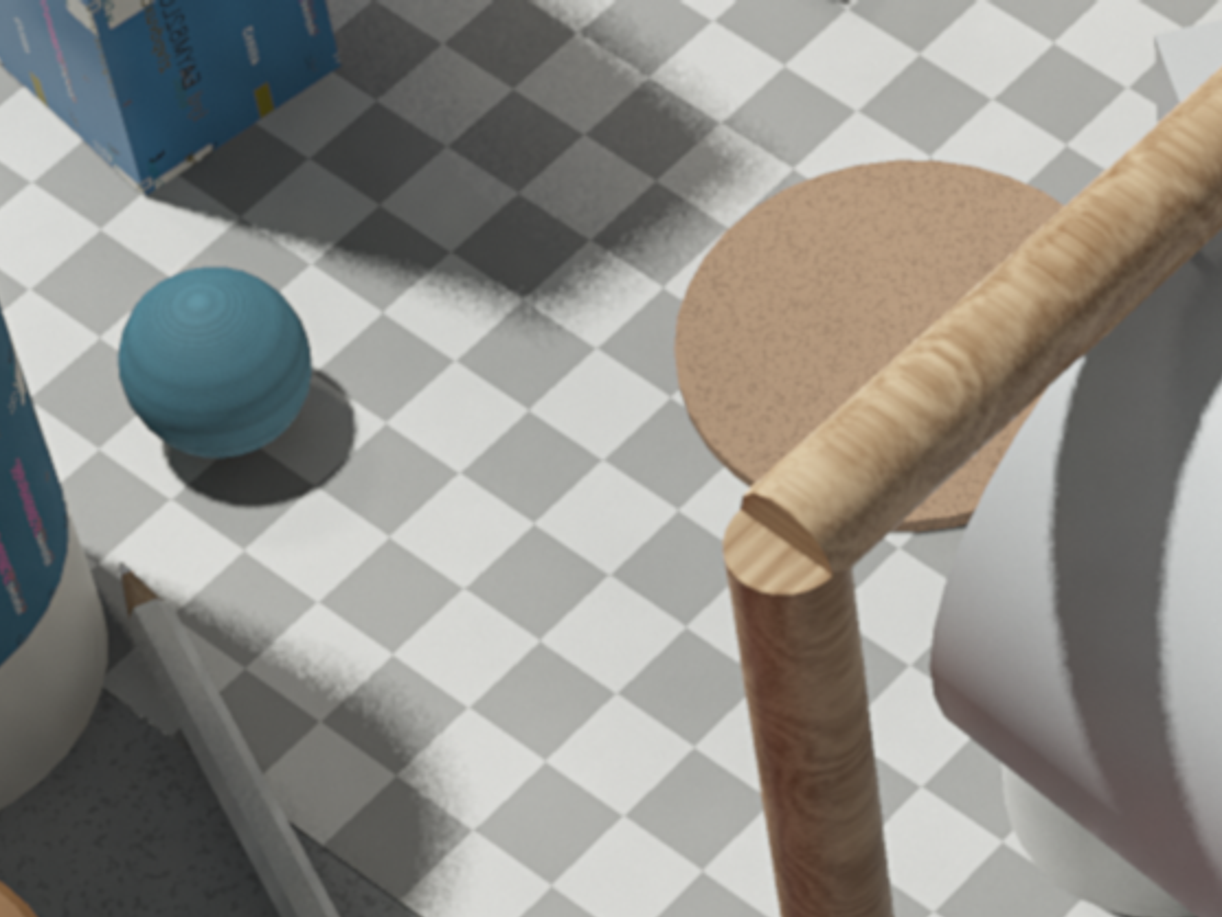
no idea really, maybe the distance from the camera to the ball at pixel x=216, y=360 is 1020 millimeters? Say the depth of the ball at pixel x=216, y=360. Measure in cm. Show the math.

Physical size ~ 3.9 cm
Endpoints: (128, 318), (301, 405)
Apparent size = sqrt((301 - 128)**2 + (405 - 318)**2) = 194 px
Focal length ~ 5060 px
Distance from the camera = focal length * physical size / apparent size = 5060 * 3.9 / 194 = 101.7 cm
